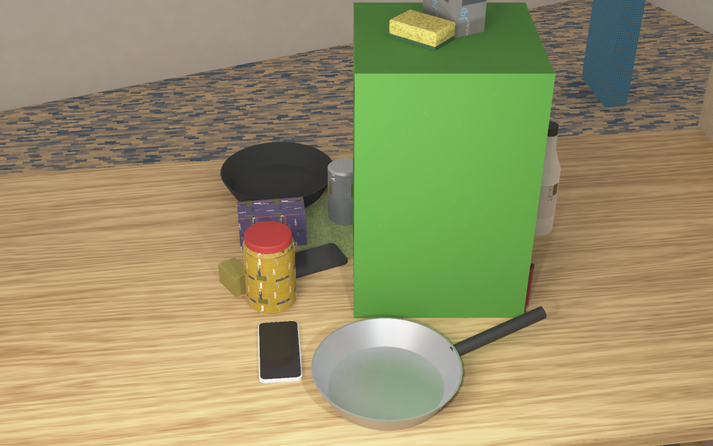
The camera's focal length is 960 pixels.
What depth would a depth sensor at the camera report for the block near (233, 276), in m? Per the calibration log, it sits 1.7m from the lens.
1.7

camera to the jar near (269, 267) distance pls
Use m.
1.62

